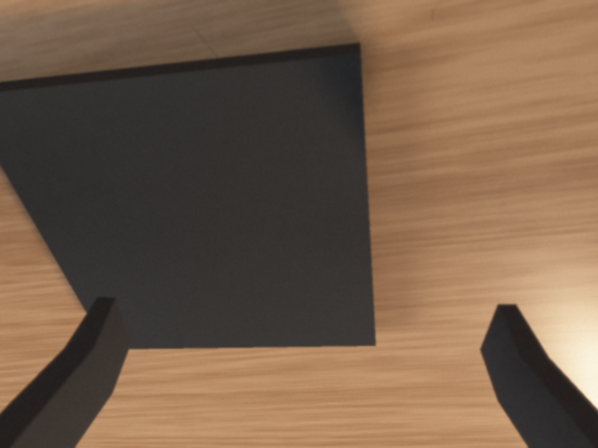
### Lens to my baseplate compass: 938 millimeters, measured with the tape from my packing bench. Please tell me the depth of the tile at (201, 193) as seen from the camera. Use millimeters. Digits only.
135

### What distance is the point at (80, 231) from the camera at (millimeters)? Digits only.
147

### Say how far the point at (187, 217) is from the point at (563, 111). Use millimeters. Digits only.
107

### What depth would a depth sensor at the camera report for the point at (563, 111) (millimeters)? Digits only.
120

